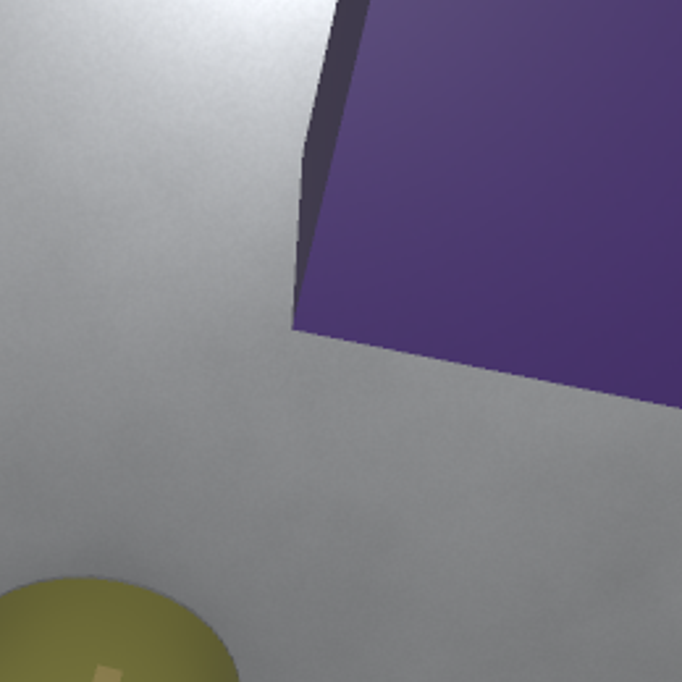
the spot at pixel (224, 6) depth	6 inches
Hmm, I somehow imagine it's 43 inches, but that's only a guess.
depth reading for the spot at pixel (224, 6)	6 inches
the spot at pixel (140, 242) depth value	6 inches
